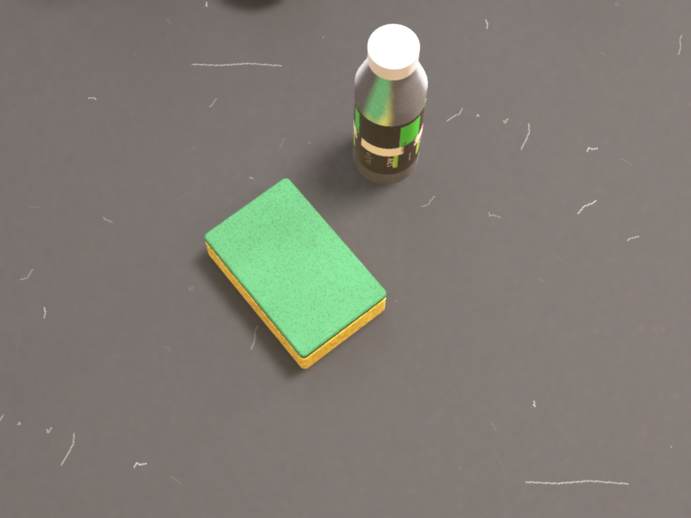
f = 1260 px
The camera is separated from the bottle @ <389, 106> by 75.8 centimetres.
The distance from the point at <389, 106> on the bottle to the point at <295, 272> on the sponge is 12.2 centimetres.
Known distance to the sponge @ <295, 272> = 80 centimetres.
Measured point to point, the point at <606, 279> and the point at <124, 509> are 34.2 centimetres apart.
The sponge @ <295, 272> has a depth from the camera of 80 centimetres.
